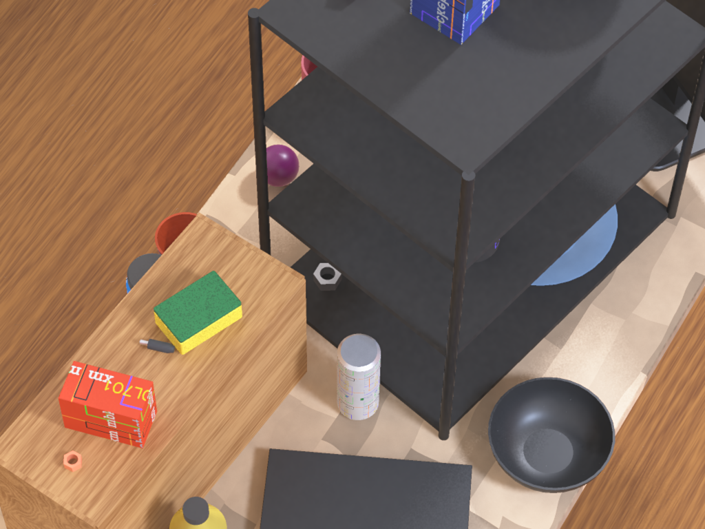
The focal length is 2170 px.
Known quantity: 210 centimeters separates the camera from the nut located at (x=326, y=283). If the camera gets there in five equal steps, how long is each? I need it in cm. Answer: That comes to 42 centimeters.
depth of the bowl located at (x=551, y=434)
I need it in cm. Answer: 203 centimeters from the camera.
